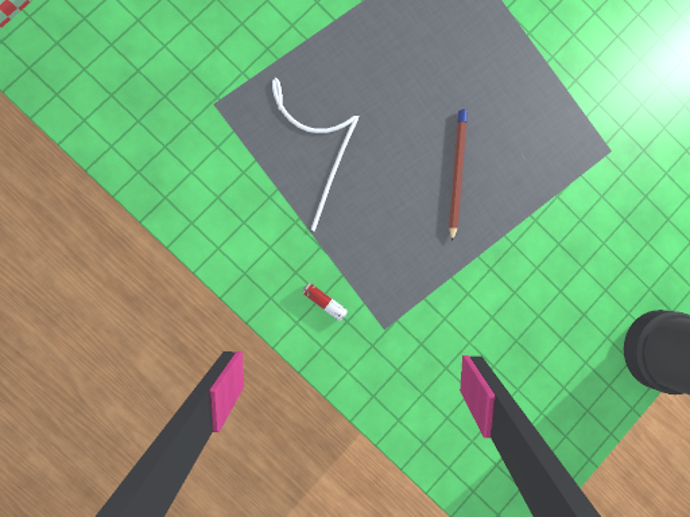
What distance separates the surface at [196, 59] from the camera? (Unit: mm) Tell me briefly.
Somewhere near 385 millimetres.
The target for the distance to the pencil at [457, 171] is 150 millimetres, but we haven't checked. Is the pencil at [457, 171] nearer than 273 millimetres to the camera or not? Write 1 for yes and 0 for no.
0
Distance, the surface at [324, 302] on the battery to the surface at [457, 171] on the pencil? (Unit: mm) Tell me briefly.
I get 199 millimetres.
